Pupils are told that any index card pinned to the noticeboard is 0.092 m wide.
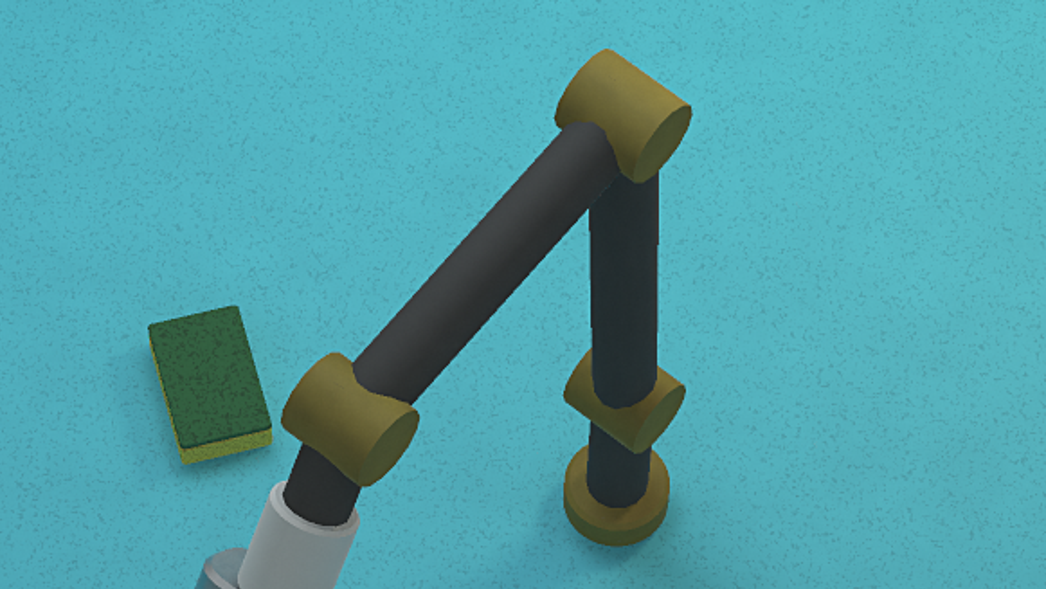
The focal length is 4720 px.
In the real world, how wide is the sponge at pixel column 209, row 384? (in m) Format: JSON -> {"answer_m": 0.07}
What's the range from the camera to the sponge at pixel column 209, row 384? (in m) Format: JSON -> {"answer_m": 3.66}
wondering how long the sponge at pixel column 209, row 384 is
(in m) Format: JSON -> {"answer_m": 0.12}
